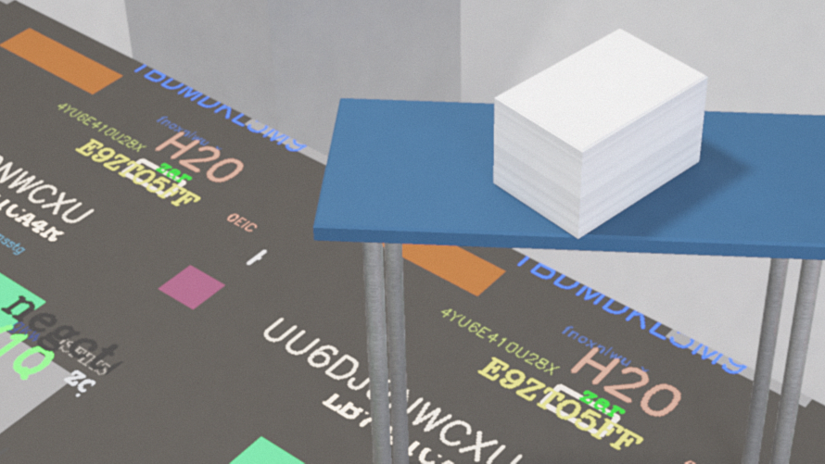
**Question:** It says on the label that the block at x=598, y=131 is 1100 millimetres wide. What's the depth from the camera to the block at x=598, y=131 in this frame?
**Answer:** ~588 millimetres

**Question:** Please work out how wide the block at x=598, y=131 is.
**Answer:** I think there's been a mix-up: it looks like 58 millimetres, not 1100 millimetres.

